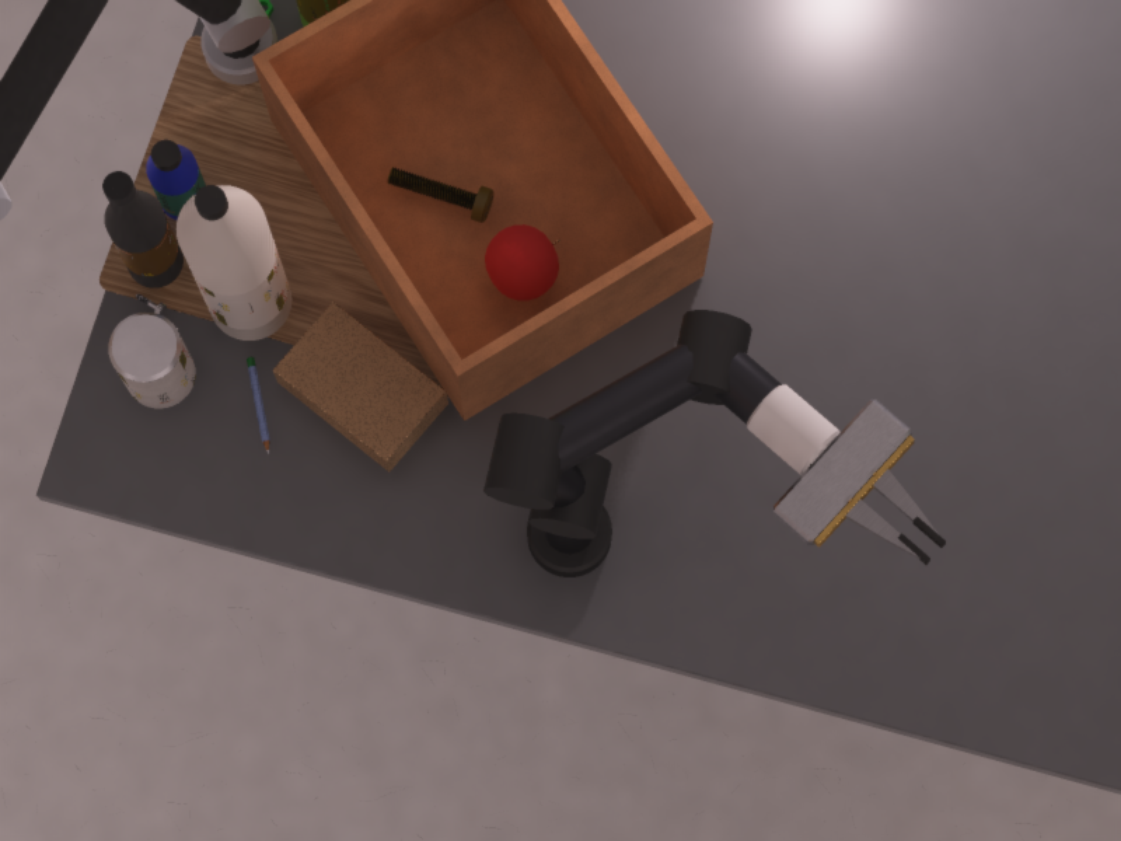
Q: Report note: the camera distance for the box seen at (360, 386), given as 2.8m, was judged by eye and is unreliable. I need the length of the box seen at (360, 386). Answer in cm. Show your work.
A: Distance ≈ 253.6 cm
Endpoints: (300, 337), (420, 434)
Size in the image = √((420 − 300)² + (434 − 337)²) = 154 px
Focal length ≈ 2450 px
Real size = distance × size in the image ÷ focal length = 253.6 × 154 ÷ 2450 = 15.9 cm
